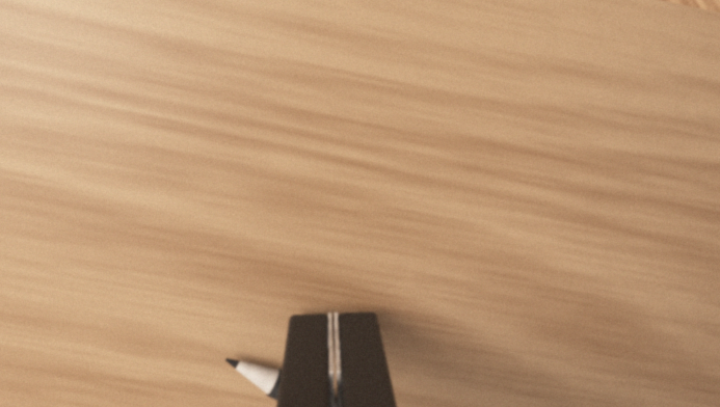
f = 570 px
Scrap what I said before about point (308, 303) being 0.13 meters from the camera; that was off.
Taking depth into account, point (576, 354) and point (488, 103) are 0.081 meters apart.
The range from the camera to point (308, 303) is 0.166 meters.
